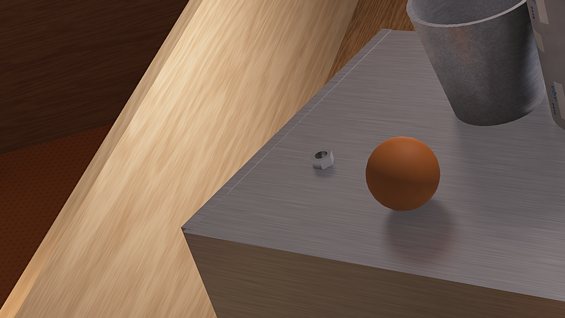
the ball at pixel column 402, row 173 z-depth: 77 cm
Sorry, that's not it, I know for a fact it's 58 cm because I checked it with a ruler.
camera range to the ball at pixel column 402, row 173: 58 cm
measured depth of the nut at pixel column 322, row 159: 65 cm
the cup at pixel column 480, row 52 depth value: 61 cm
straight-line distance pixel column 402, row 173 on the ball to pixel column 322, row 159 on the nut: 8 cm
